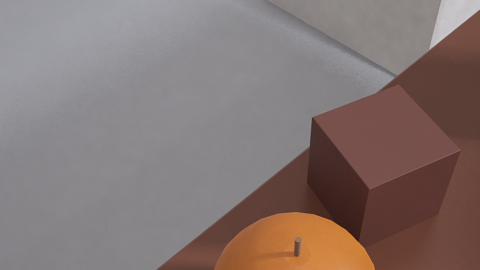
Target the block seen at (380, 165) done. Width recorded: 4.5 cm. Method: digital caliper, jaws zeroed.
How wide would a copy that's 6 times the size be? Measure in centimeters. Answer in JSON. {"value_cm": 27}
